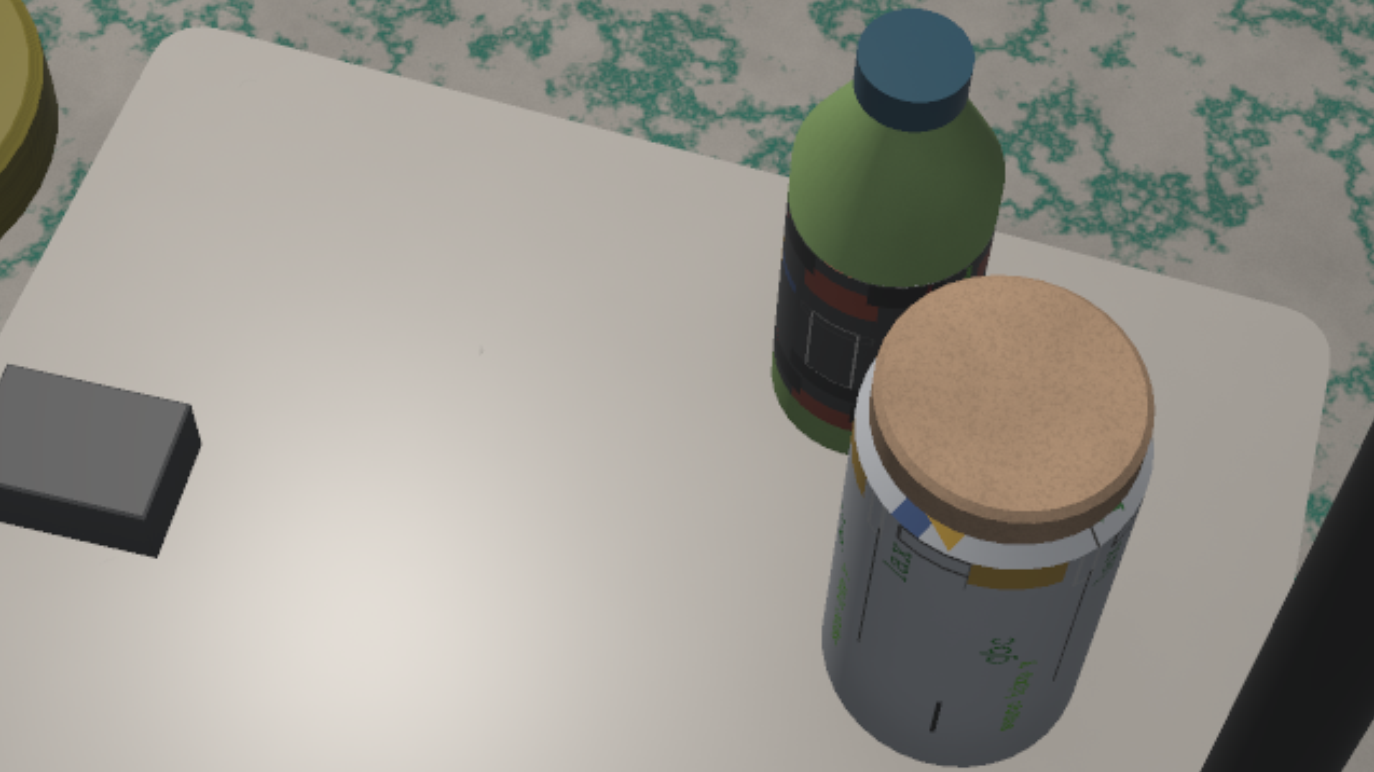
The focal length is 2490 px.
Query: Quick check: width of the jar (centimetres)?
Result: That'd be about 6.9 centimetres.
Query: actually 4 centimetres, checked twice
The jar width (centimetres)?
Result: 4 centimetres wide.
